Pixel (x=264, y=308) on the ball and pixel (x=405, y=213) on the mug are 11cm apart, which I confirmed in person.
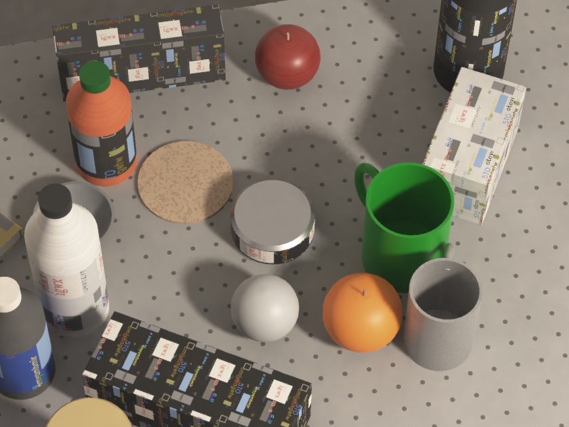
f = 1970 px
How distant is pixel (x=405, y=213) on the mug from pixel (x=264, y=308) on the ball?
11cm
